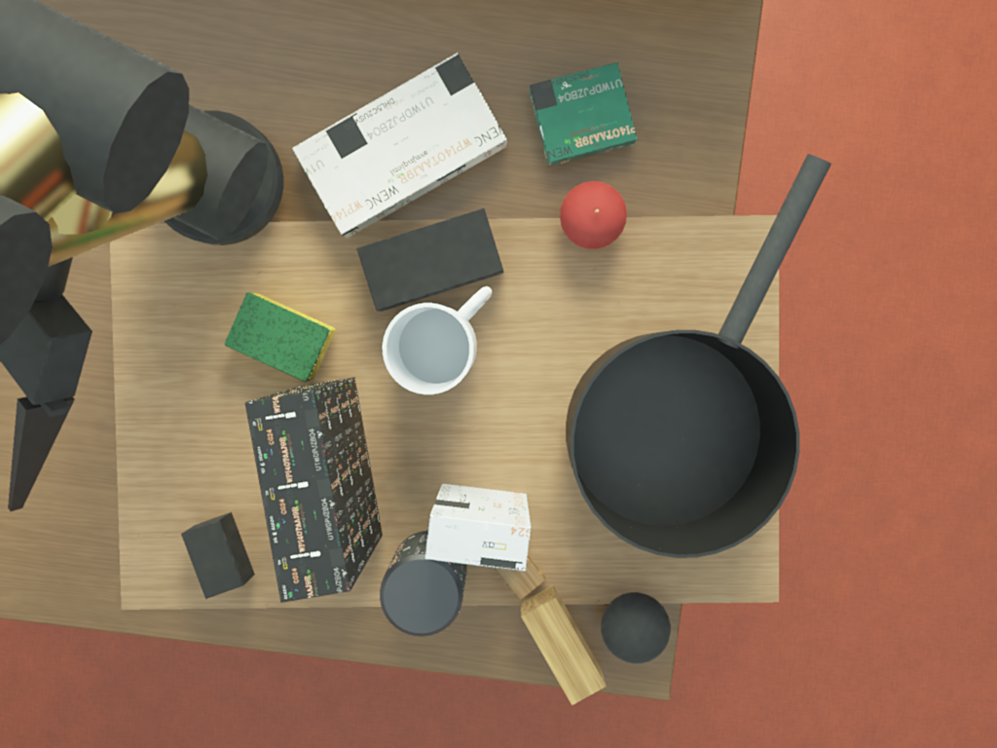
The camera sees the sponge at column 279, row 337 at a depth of 935 mm.
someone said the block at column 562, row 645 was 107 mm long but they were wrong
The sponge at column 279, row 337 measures 58 mm across.
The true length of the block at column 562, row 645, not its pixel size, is 106 mm.
